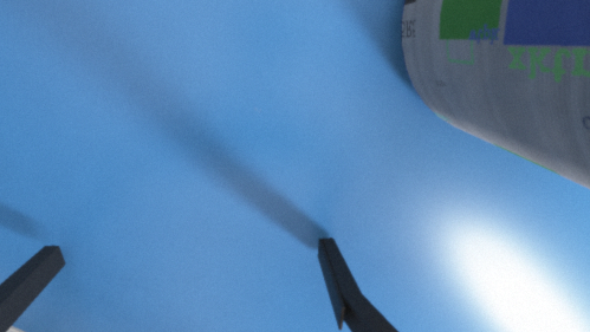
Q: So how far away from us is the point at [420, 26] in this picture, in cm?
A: 7.4 centimetres.
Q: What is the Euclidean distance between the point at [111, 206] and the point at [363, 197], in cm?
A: 9.7 centimetres.
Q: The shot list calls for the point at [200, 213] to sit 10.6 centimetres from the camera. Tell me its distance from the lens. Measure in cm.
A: 10.8 centimetres.
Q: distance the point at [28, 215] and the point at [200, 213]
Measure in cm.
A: 6.8 centimetres.
